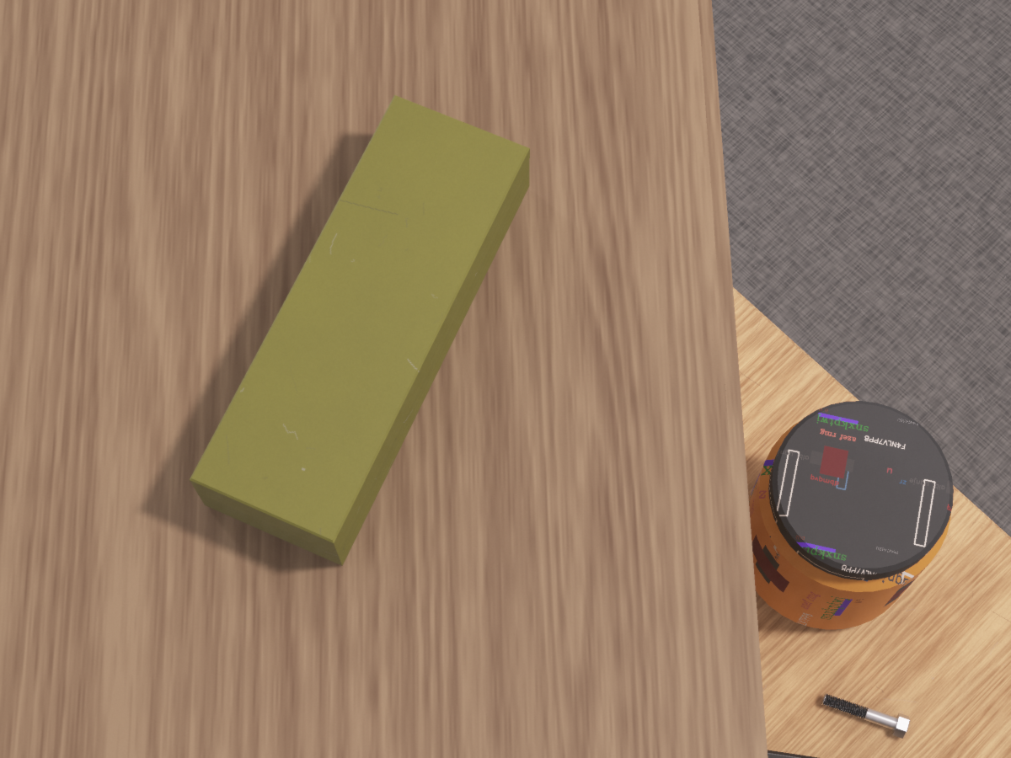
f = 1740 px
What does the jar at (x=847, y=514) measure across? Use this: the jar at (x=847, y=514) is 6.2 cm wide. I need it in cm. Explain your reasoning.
Real size ~ 6.2 cm (given)
Answer: 6.2 cm
